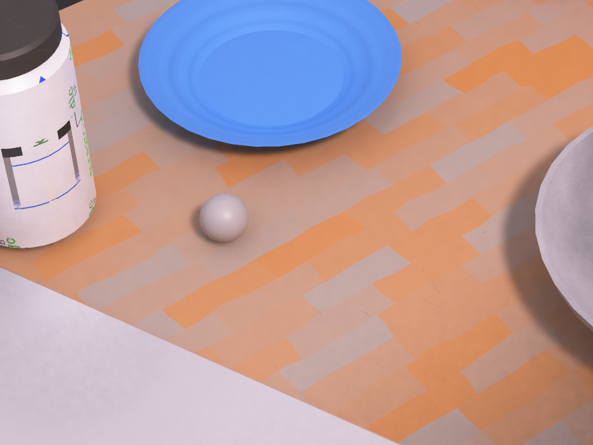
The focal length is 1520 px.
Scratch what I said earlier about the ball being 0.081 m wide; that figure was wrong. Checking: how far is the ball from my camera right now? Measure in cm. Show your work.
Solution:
True span ~ 2.5 cm
Edge pixels: (199, 217), (248, 217)
Span in the image = 248 - 199 = 49 px
Distance = focal length * true span / span in the image = 1520 * 2.5 / 49 = 77.6 cm
